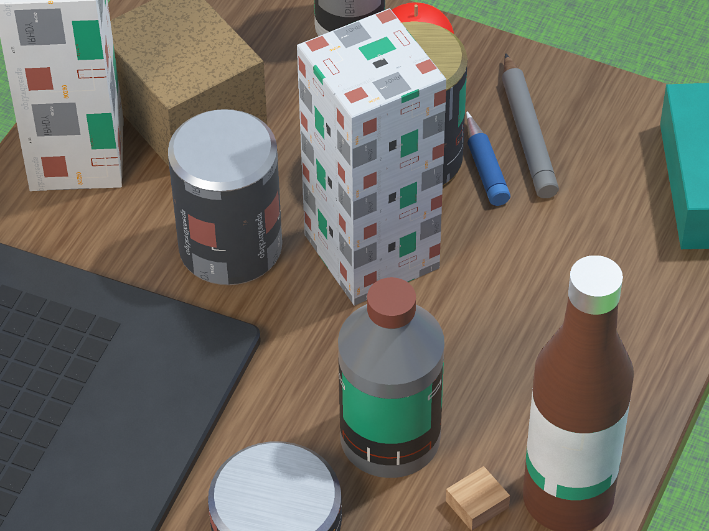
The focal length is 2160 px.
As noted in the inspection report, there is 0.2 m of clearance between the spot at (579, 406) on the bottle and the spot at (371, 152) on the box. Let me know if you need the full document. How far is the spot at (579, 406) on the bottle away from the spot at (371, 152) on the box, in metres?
0.2 m
